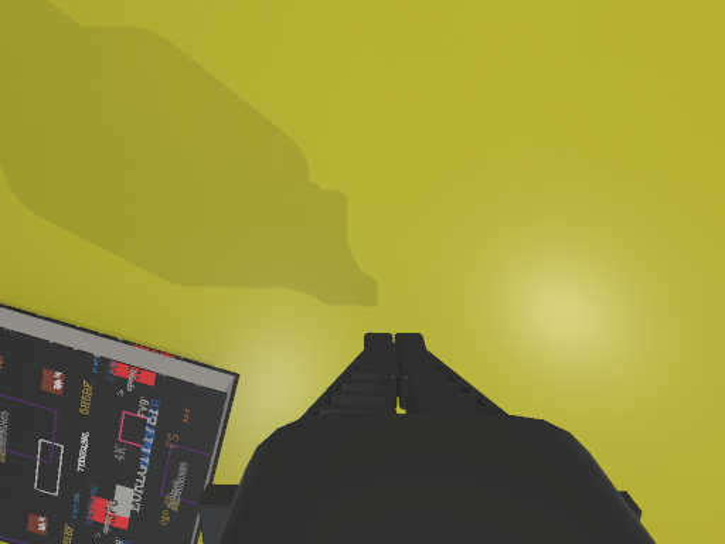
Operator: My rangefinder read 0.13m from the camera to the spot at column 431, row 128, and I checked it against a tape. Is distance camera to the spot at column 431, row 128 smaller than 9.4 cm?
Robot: No.
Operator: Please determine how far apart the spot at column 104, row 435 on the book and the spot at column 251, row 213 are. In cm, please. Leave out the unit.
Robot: 9.9
